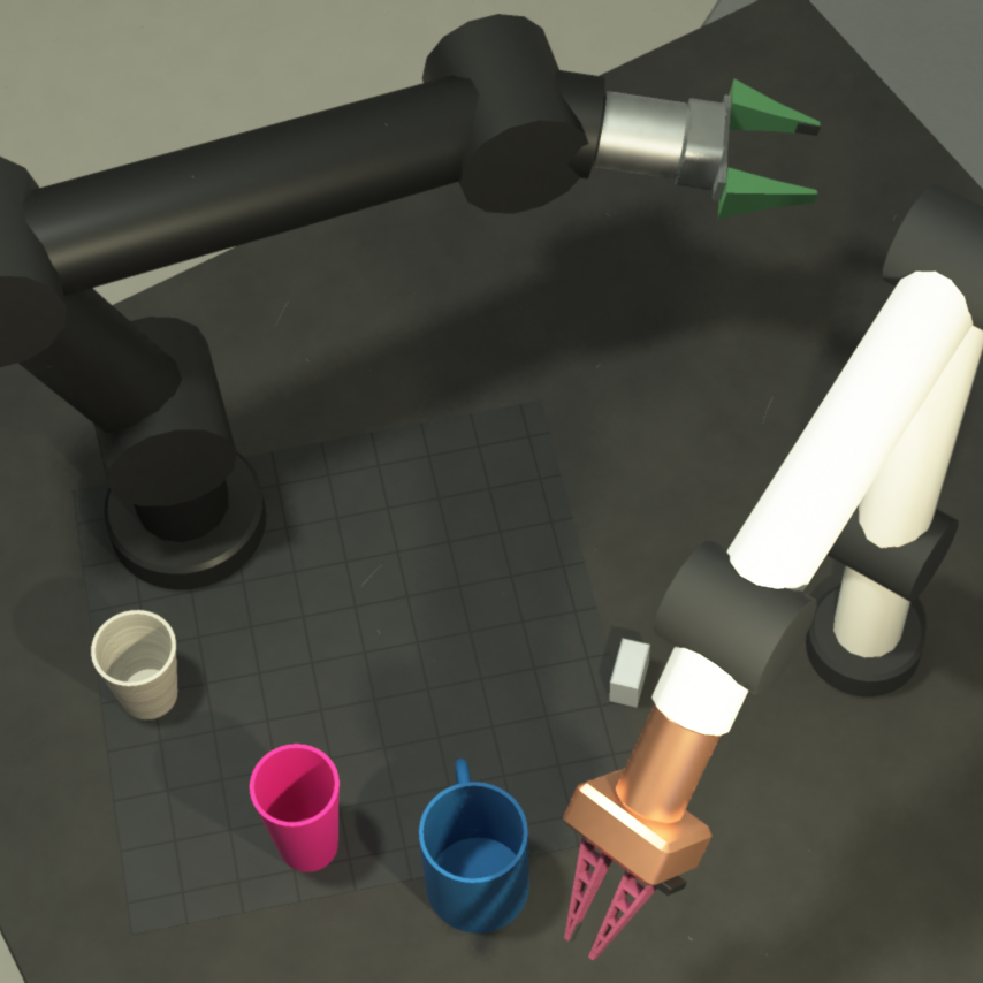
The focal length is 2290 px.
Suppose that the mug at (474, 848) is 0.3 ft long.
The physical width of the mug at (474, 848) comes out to 0.2 ft.
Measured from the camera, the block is 4.7 ft away.
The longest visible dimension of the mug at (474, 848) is 0.3 ft.
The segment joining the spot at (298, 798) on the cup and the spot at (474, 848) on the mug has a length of 0.4 ft.
